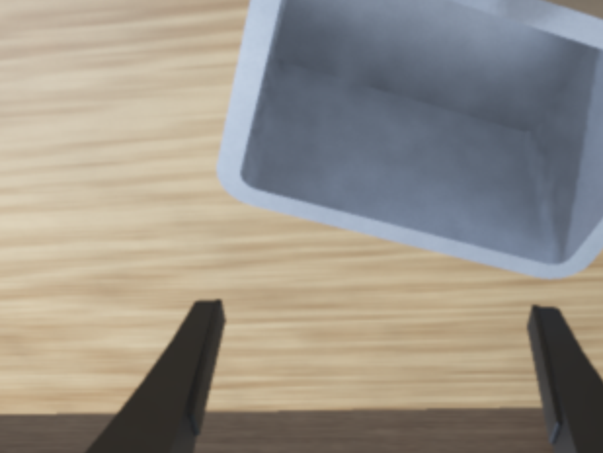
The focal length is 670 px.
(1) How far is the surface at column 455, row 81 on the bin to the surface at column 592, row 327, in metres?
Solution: Approximately 0.175 meters.
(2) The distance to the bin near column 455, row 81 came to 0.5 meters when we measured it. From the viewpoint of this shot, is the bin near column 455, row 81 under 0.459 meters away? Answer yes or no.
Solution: No.
